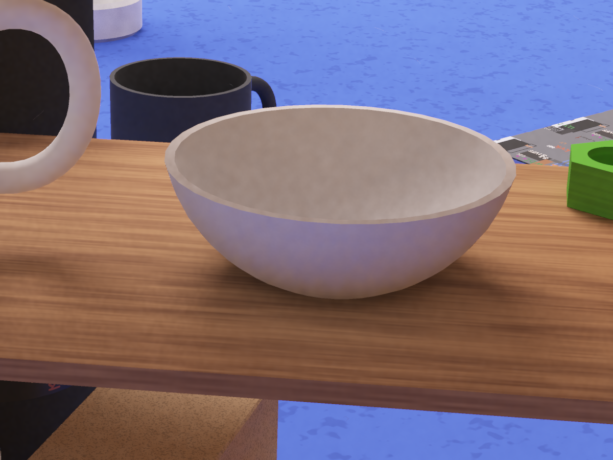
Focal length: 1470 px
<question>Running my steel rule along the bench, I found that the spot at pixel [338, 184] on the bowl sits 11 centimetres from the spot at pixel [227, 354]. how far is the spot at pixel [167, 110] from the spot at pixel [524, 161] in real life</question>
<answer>26 centimetres</answer>
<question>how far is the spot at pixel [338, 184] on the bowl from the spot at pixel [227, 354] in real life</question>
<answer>11 centimetres</answer>
